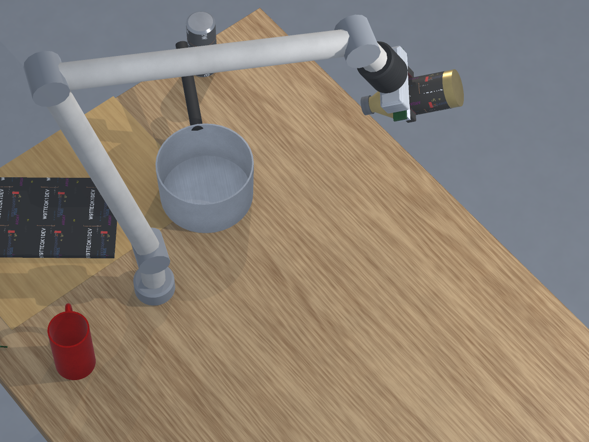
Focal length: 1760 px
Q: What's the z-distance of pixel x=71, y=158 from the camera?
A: approximately 3.17 m
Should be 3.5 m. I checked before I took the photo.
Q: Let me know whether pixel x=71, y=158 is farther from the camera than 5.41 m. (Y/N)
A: N
